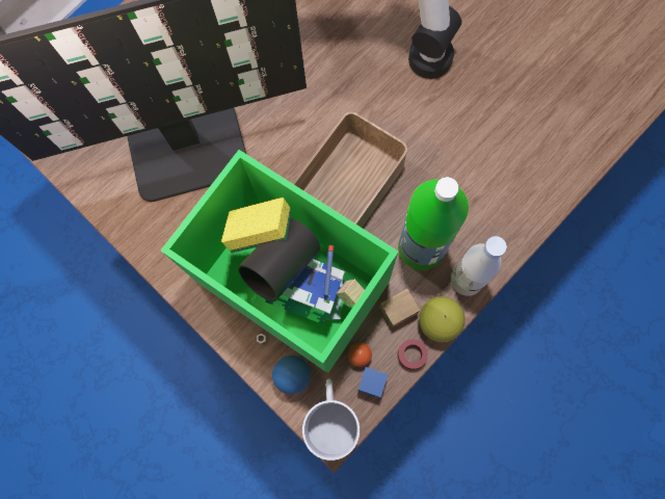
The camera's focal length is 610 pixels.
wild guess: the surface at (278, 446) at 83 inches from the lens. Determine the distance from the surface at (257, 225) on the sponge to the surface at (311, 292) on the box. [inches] 6.1 inches
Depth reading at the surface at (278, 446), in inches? 64.3 inches
